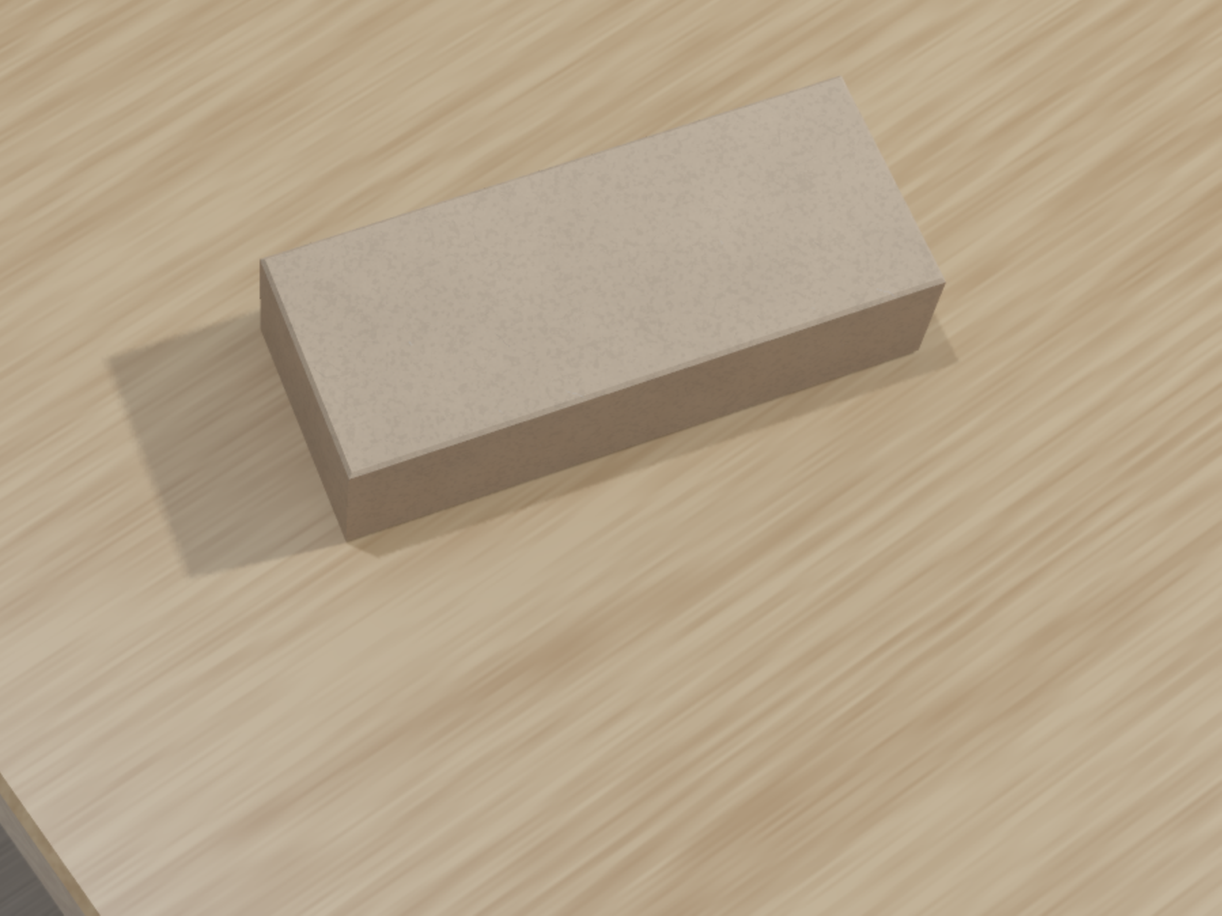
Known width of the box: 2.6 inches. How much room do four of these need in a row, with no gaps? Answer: 10.4 inches
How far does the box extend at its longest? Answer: ~5.8 inches
